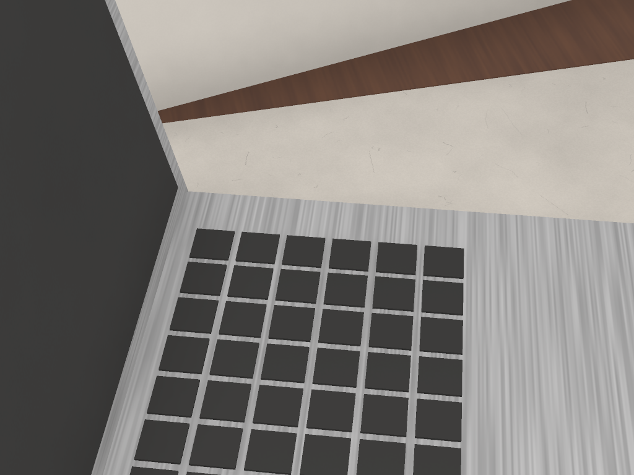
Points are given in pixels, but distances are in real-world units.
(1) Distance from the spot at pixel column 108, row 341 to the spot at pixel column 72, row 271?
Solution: 36 mm
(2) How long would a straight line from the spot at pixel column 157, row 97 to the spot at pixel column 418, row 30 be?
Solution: 143 mm
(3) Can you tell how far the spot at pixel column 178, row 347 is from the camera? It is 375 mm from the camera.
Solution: 375 mm
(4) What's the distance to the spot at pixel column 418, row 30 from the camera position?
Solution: 526 mm
